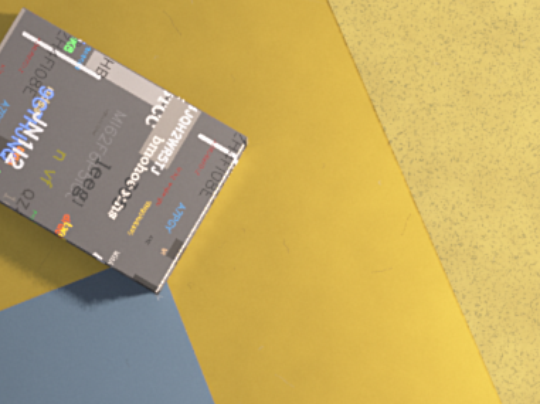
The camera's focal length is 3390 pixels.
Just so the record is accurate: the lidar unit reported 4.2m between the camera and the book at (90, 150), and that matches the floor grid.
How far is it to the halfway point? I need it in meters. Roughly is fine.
2.1m

